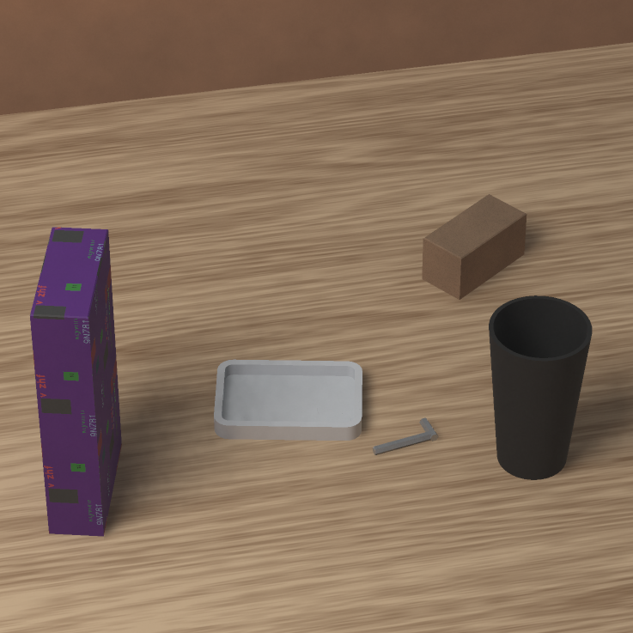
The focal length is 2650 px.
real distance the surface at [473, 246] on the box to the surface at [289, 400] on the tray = 0.19 m
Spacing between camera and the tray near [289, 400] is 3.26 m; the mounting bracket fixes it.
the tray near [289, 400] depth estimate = 3.26 m
